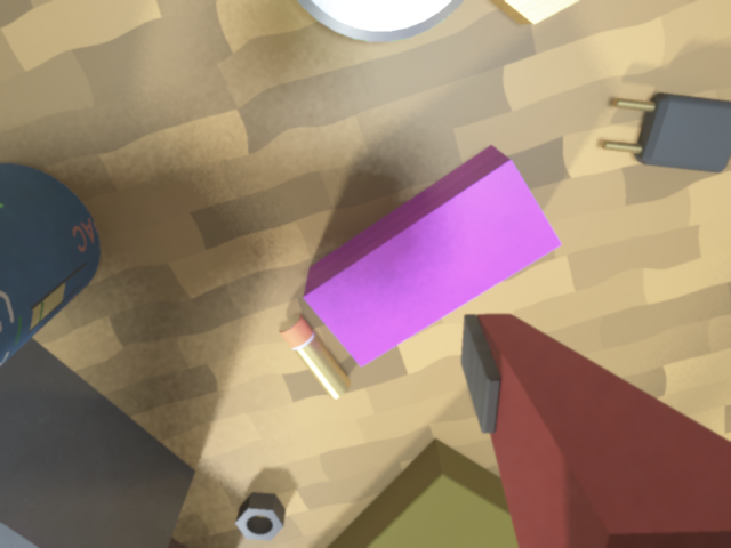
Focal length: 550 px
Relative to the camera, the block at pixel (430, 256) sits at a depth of 24.5 cm.
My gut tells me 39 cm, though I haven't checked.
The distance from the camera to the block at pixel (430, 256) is 24.5 cm.
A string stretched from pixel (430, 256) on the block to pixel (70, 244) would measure 16.1 cm.
